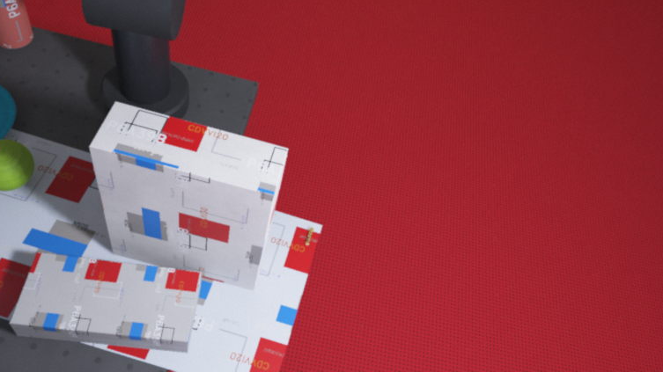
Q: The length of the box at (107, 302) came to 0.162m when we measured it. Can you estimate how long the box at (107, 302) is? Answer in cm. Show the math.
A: True size = 16.2 cm (as stated)
No estimate is needed, so the answer is 16.2 cm.
